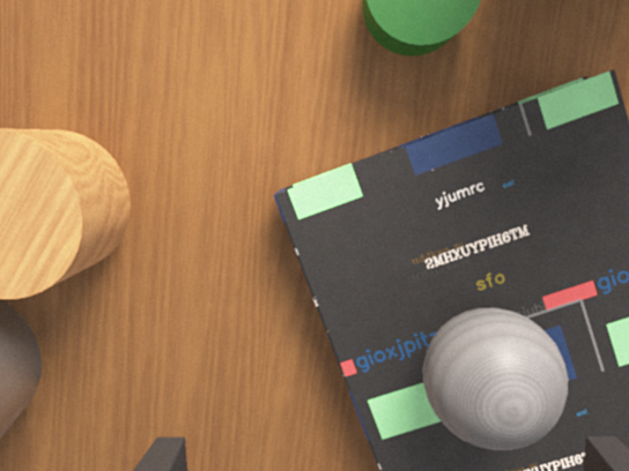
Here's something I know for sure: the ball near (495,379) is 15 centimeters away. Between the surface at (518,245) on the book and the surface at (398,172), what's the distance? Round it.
approx. 5 centimeters
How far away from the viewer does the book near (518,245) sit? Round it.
approx. 18 centimeters
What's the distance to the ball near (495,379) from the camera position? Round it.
15 centimeters
